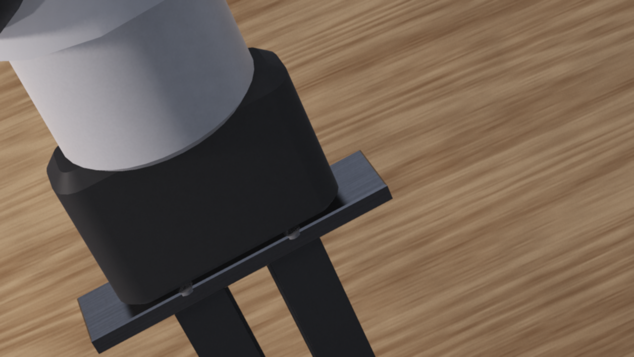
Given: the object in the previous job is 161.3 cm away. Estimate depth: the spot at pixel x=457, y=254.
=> About 75.2 cm.
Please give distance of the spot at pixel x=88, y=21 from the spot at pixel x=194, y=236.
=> About 8.9 cm.
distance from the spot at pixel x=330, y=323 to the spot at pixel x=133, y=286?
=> About 6.5 cm.
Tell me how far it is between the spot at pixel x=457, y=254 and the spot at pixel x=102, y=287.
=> About 37.4 cm.
